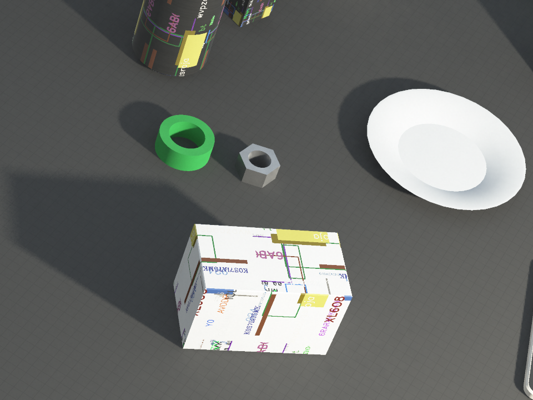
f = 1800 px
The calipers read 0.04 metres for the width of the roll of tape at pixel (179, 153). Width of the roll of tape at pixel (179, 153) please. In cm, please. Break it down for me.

True span = 4.0 cm, as given
There's nothing to calculate: the width is 4.0 cm.
